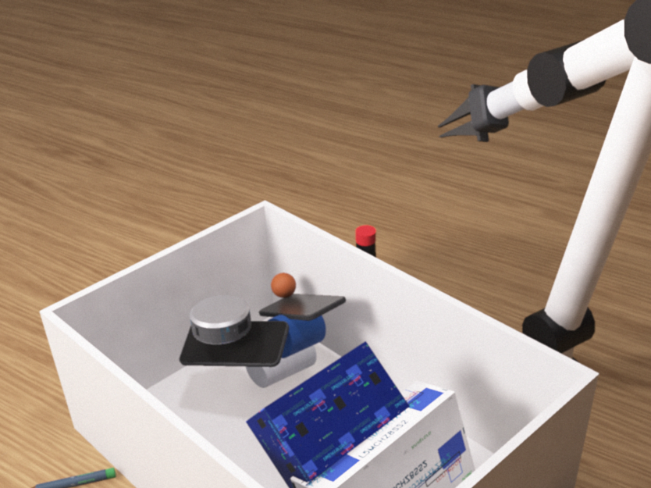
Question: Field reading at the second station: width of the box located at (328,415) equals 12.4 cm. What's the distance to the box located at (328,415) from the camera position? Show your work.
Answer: True span ≈ 12.4 cm (from the question)
Edge pixels: (305, 381), (351, 449)
Apparent span = √((351 − 305)² + (449 − 381)²) = 82 px
Focal length ≈ 840 px
Distance = focal length × true span ÷ apparent span = 840 × 12.4 ÷ 82 = 127.0 cm
